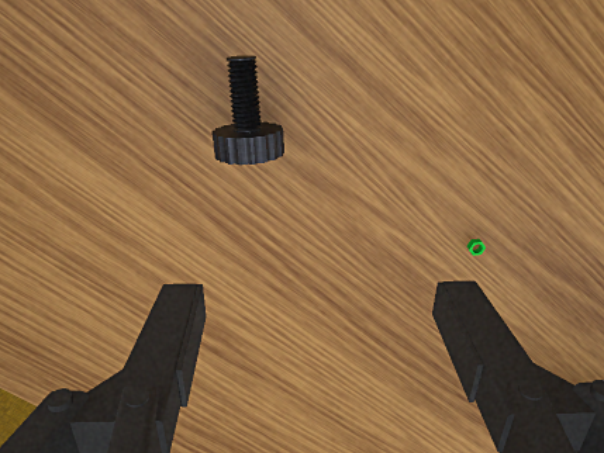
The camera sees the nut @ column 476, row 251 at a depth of 321mm.
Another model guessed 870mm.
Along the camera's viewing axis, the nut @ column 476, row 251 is 321mm out.
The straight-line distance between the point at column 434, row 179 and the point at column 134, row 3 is 196mm.
